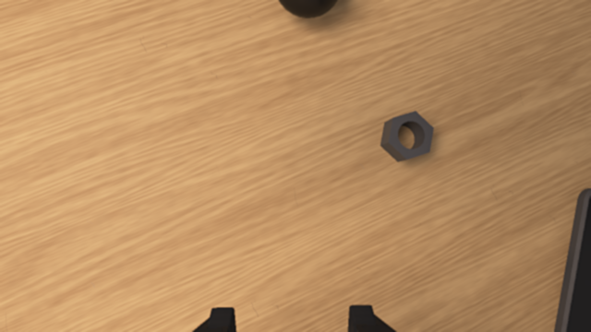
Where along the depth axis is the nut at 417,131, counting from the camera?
232 mm
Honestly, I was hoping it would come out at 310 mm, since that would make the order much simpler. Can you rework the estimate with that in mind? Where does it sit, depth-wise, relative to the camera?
232 mm
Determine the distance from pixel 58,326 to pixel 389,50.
243 mm
